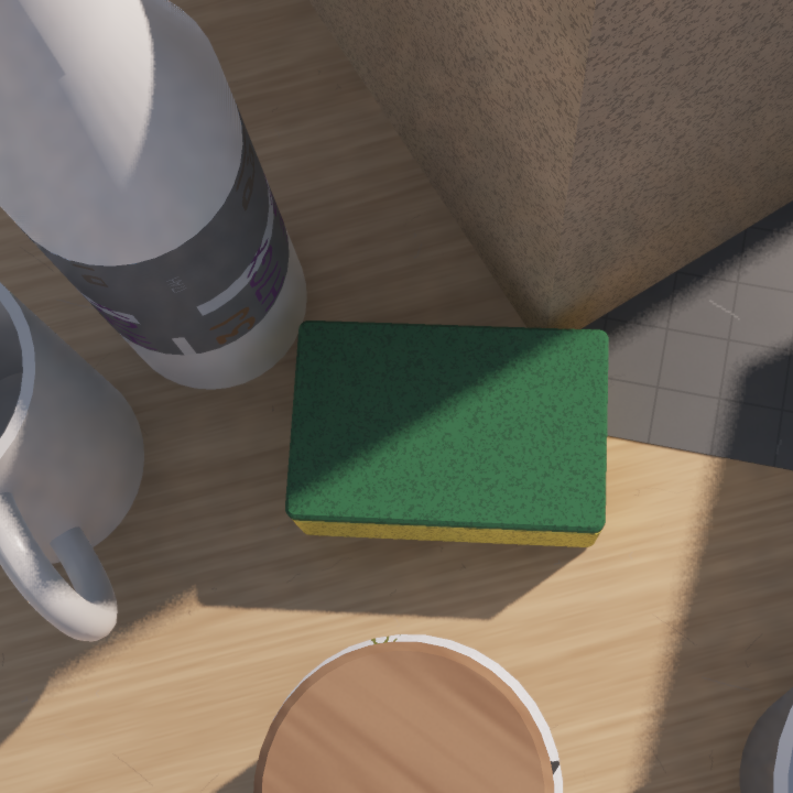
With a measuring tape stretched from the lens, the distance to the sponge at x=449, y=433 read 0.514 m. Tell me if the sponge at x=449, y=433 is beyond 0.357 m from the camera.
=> yes
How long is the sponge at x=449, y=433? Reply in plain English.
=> 0.124 m end to end.
